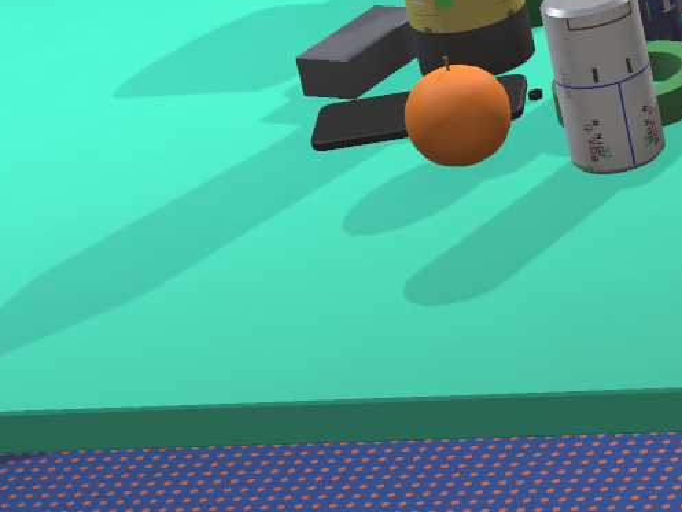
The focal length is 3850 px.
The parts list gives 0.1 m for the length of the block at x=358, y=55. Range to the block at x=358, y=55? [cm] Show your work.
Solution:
Actual span ≈ 10.0 cm (given)
Endpoints: (304, 93), (410, 22)
Apparent span = √((410 - 304)² + (93 - 22)²) = 128 px
Depth = focal length × actual span / apparent span = 3850 × 10.0 / 128 = 300.8 cm
